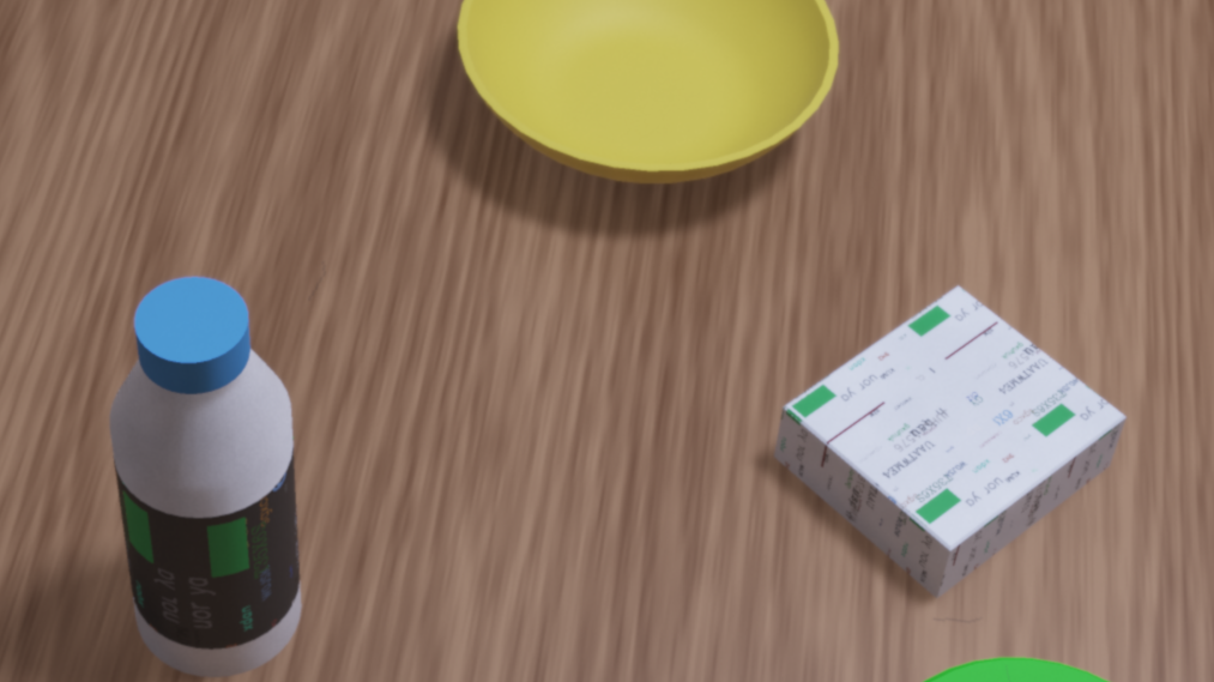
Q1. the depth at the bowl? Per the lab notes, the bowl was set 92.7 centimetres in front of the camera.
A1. 92.7 centimetres

